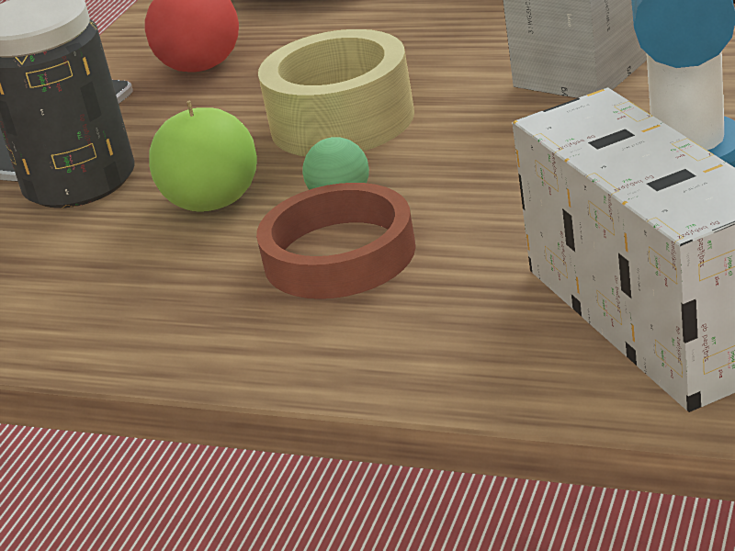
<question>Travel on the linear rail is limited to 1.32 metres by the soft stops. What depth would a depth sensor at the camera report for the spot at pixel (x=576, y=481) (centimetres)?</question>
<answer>about 74.2cm</answer>
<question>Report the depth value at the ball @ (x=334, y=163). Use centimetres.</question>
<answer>about 93.5cm</answer>
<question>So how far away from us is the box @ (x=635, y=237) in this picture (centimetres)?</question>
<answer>about 71.8cm</answer>
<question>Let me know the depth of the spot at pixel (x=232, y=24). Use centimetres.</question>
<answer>about 115.3cm</answer>
